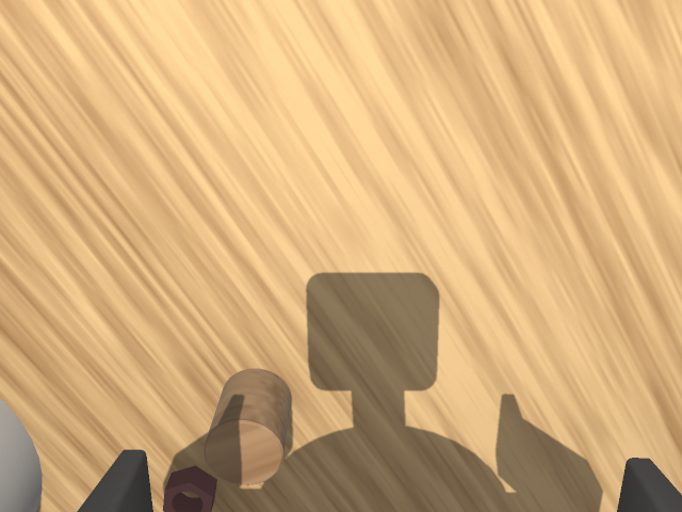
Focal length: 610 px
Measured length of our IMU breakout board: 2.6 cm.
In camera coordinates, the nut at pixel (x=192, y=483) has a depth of 24 cm.
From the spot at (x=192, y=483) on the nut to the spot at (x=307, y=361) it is 7 cm.
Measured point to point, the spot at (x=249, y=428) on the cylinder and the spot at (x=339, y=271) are 6 cm apart.
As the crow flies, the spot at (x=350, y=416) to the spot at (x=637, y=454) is 12 cm.
